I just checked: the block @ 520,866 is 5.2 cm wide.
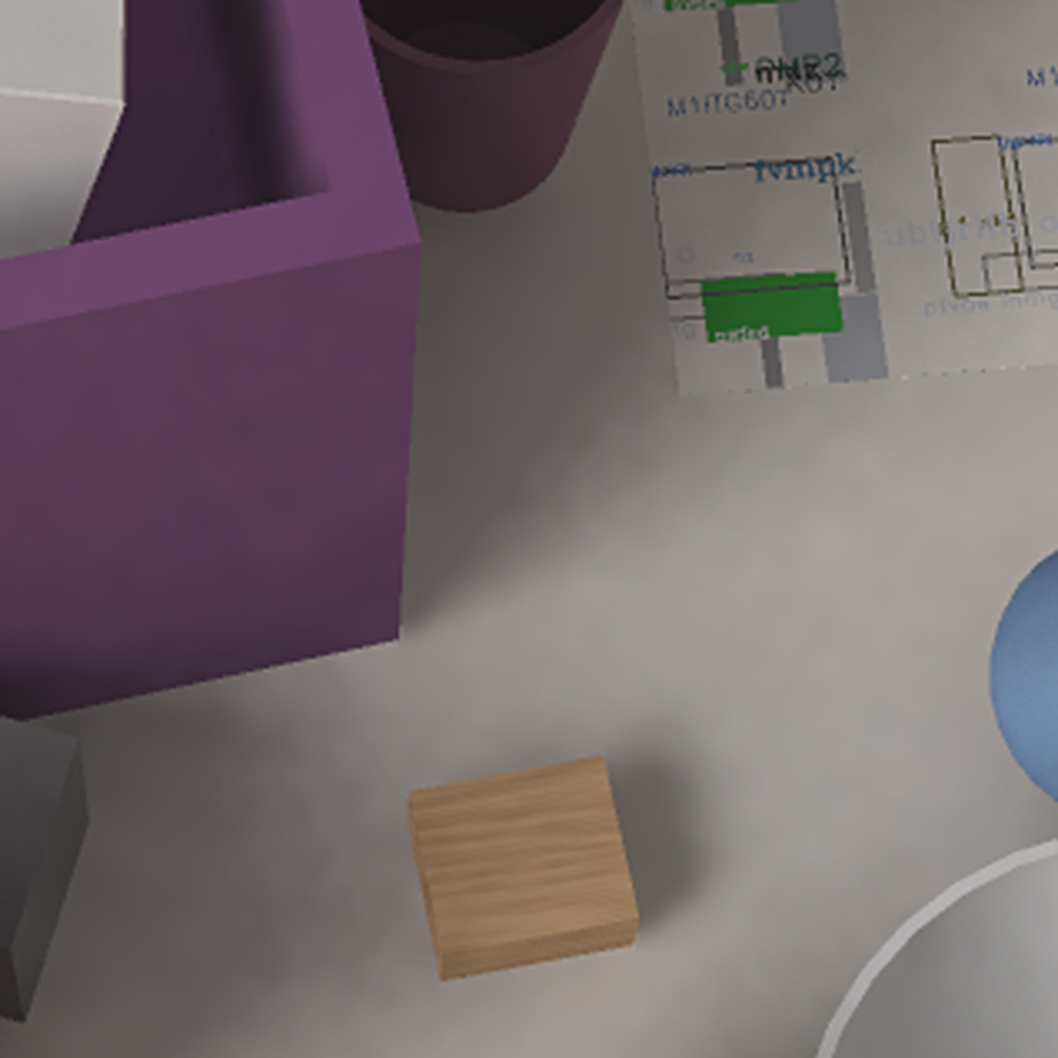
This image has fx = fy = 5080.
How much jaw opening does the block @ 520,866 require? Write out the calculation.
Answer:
Actual size: about 5.2 cm (given)
There's nothing to calculate: the width is 5.2 cm.
